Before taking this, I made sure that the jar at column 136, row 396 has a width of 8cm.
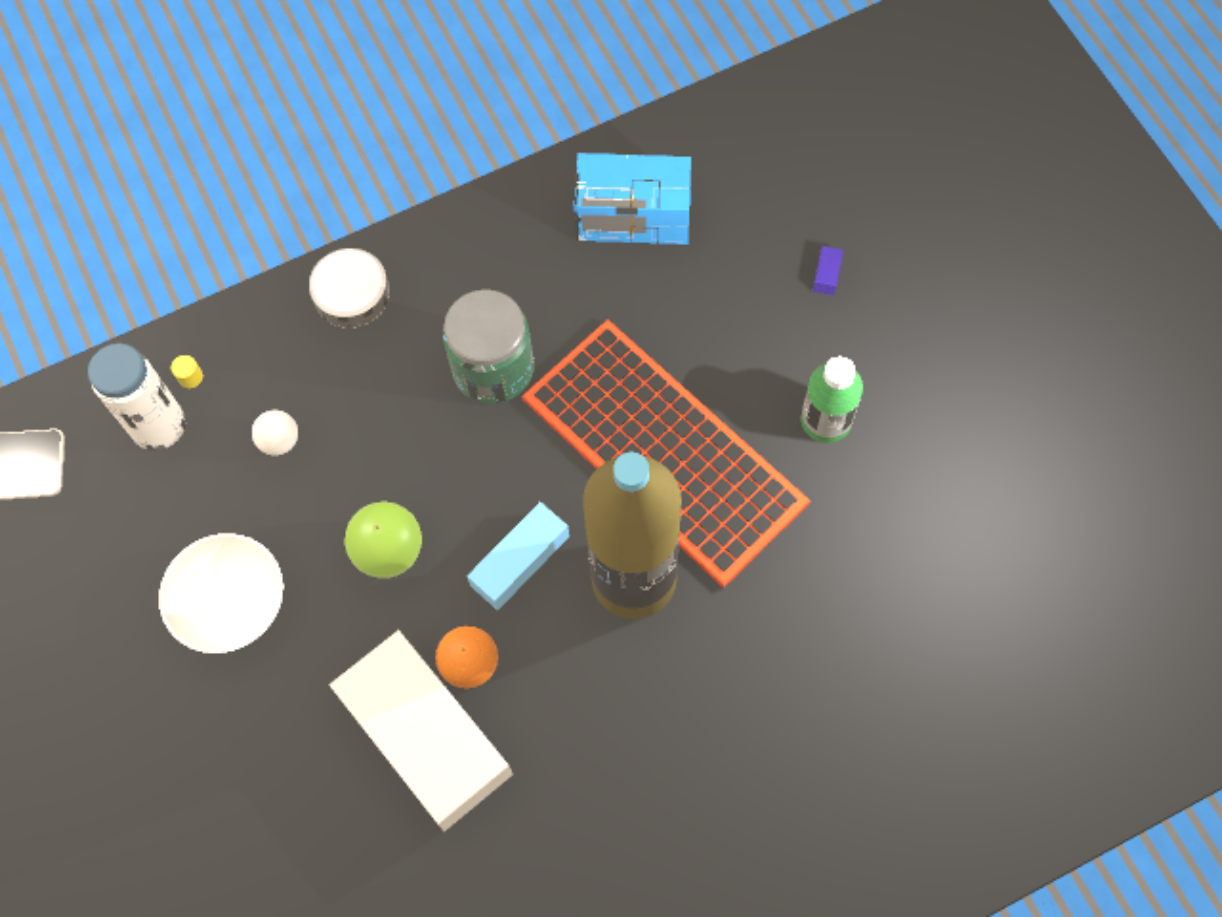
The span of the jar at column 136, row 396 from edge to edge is 8cm.
